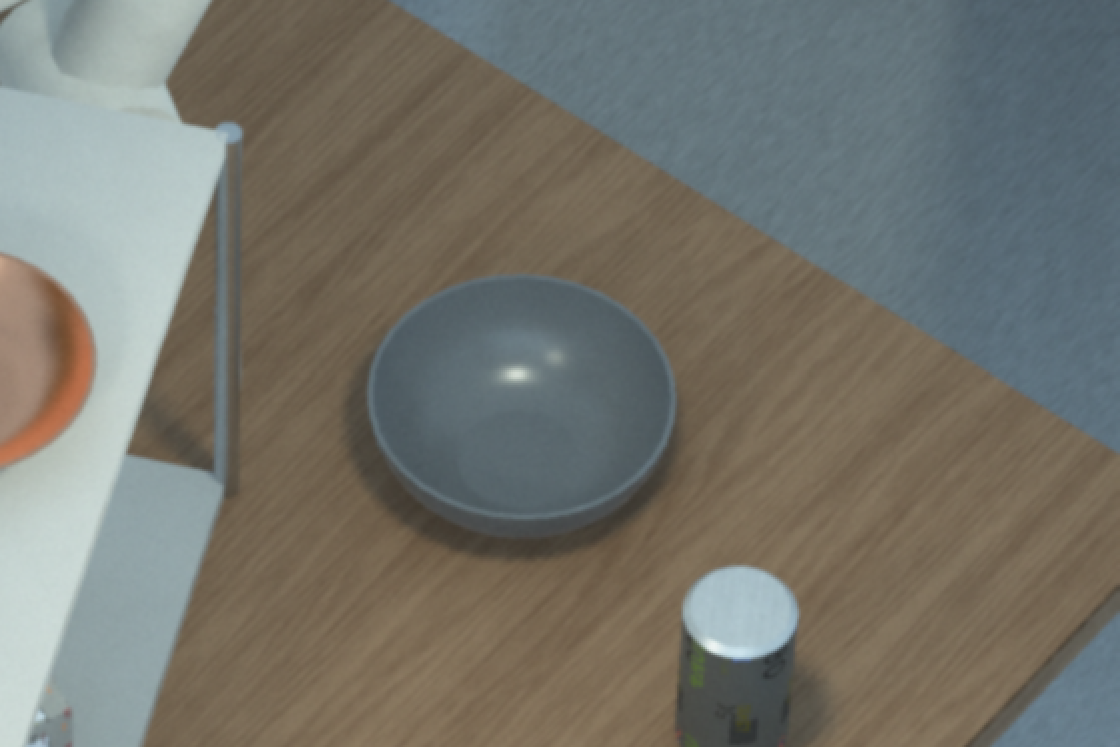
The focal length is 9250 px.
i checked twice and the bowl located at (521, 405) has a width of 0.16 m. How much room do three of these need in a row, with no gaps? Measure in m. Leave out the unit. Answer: 0.48
